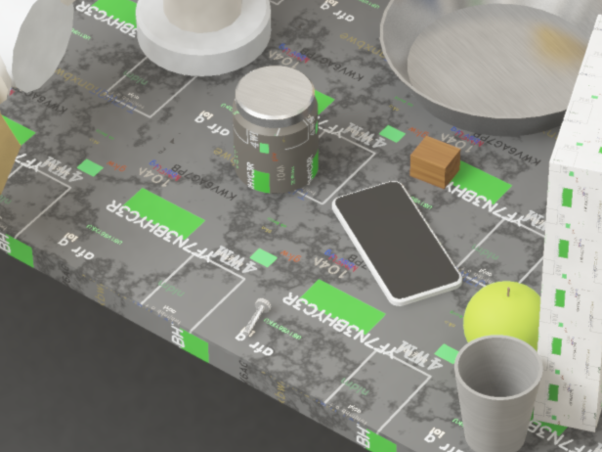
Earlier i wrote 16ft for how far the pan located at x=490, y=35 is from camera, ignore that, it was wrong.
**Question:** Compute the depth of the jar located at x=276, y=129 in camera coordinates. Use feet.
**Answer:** 9

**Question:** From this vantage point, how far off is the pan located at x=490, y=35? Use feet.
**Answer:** 9.7

